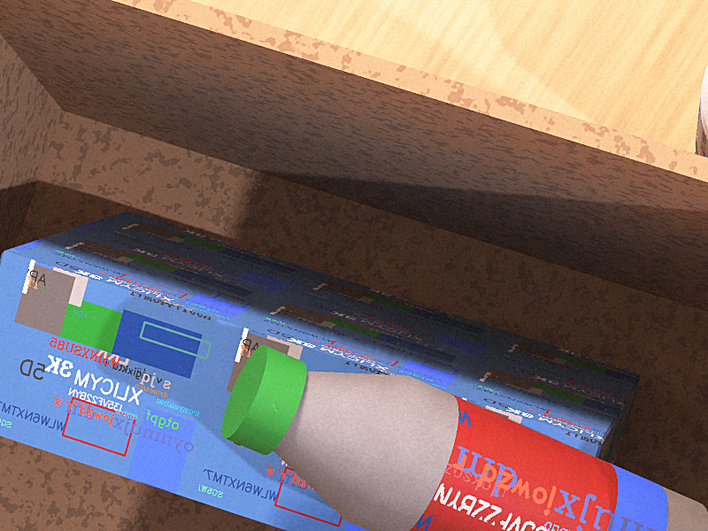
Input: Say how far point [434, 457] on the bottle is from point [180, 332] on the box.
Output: 102mm
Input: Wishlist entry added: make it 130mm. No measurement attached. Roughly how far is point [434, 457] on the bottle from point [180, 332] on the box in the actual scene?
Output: 102mm
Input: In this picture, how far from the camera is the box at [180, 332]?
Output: 899mm
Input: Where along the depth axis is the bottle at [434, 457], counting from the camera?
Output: 844mm
